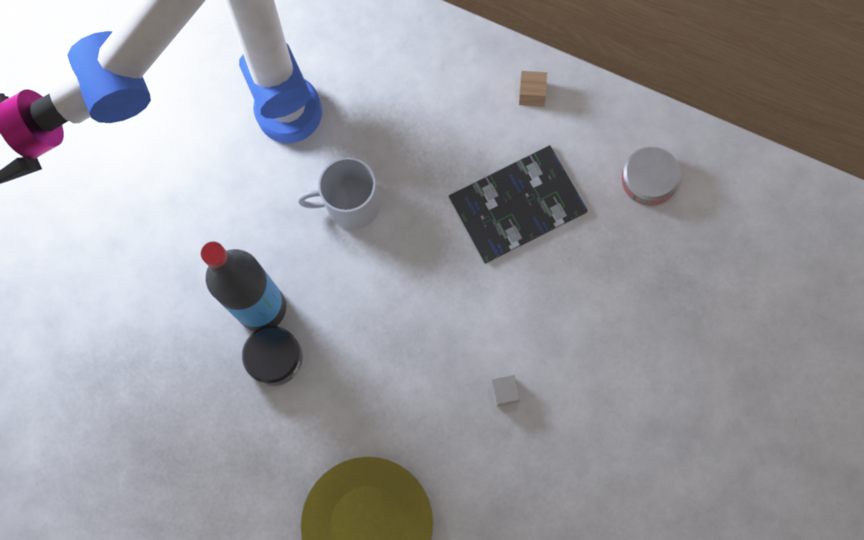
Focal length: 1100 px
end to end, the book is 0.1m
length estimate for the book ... 0.1m.
